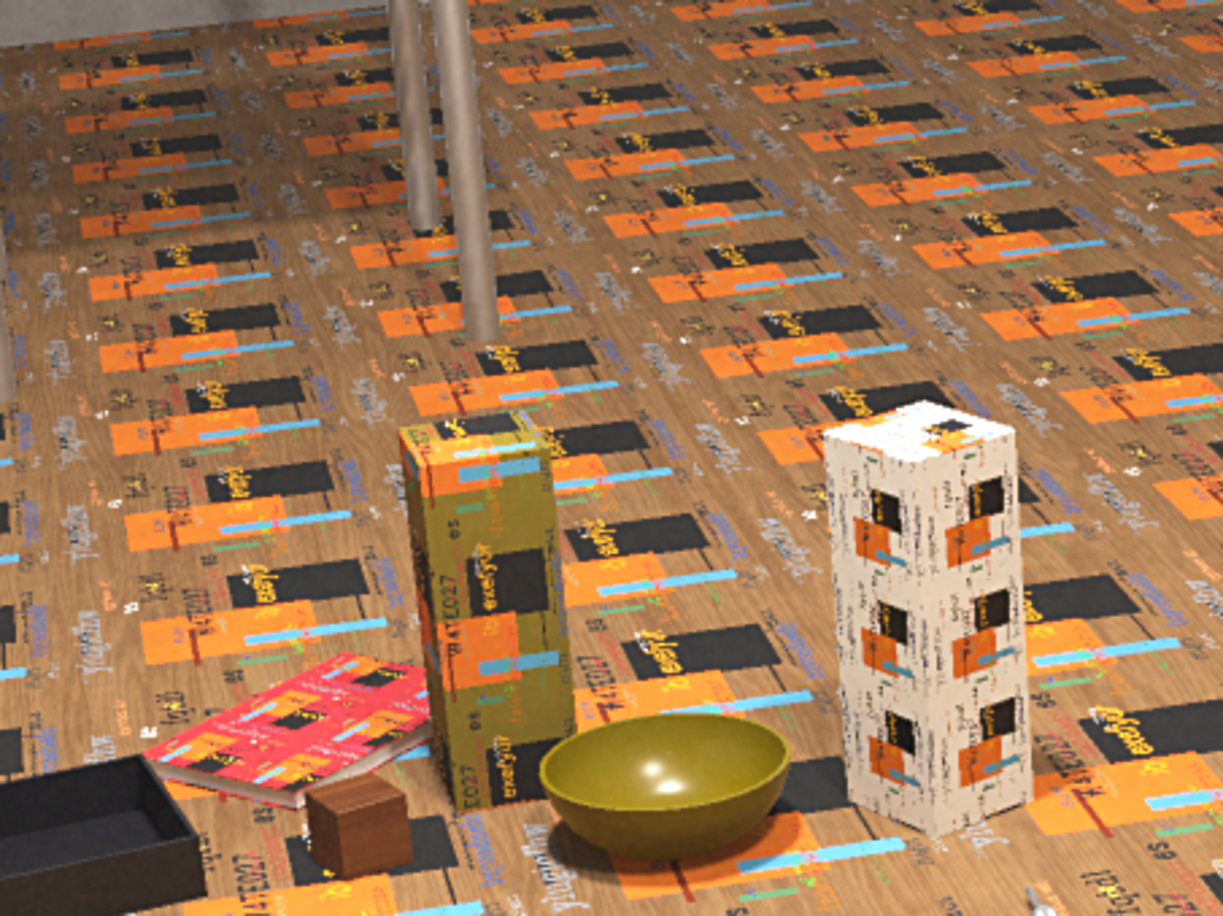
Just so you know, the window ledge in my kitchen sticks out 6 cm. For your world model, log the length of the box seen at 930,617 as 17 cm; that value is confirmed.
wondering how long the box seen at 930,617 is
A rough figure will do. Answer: 17 cm
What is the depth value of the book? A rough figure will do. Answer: 160 cm
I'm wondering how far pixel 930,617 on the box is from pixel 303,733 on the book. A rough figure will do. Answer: 31 cm
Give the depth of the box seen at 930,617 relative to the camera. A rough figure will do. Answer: 144 cm
